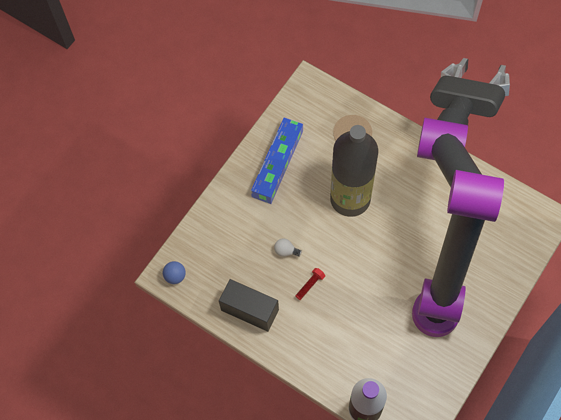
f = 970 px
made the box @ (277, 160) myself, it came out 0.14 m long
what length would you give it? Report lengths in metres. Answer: 0.14 m
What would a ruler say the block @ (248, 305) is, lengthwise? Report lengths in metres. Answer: 0.08 m
